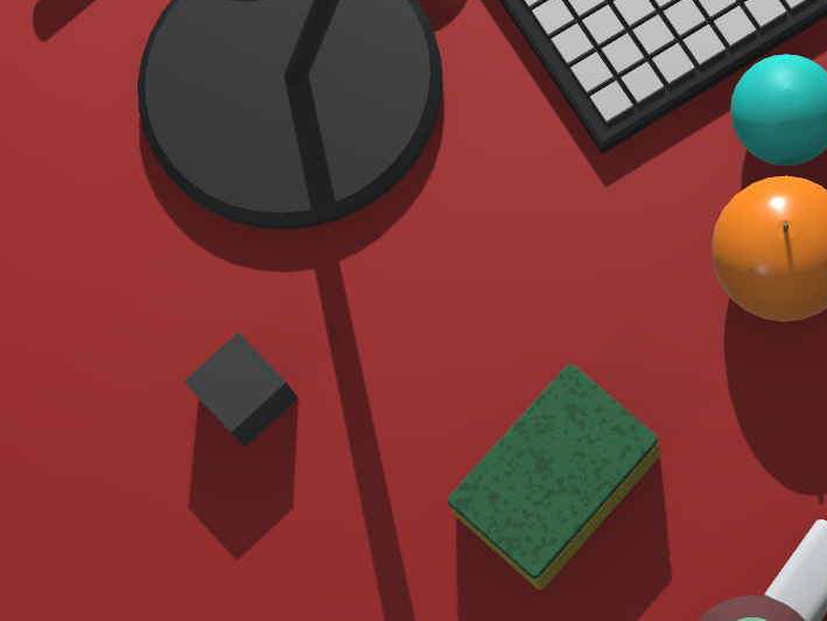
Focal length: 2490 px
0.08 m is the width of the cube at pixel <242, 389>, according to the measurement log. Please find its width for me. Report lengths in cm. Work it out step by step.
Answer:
Actual size ~ 8.0 cm (your figure)
So the width is 8.0 cm.
